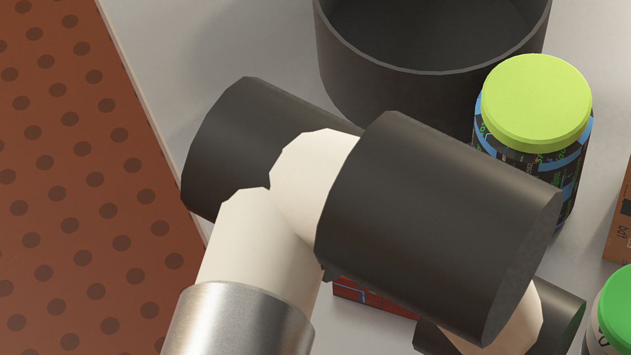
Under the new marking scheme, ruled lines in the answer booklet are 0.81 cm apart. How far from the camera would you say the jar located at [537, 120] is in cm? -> around 93.5 cm
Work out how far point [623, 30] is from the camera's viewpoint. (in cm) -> around 112.1 cm
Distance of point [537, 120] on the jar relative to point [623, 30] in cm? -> around 22.1 cm
